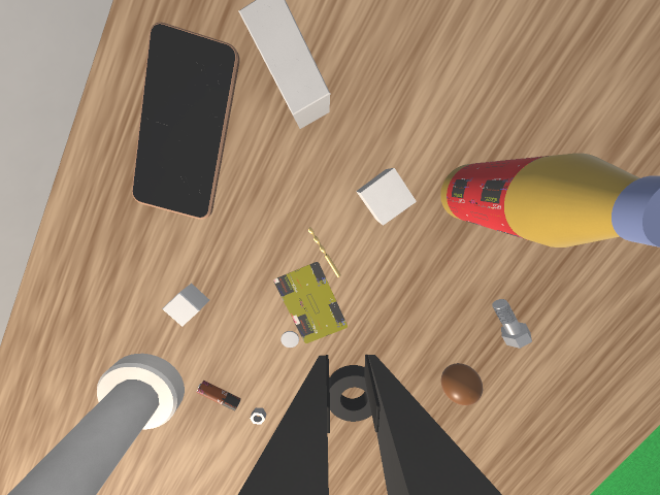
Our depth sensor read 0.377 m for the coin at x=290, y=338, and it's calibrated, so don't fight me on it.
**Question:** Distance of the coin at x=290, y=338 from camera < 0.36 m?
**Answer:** no

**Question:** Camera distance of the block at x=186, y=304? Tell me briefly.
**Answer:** Depth: 0.332 m.

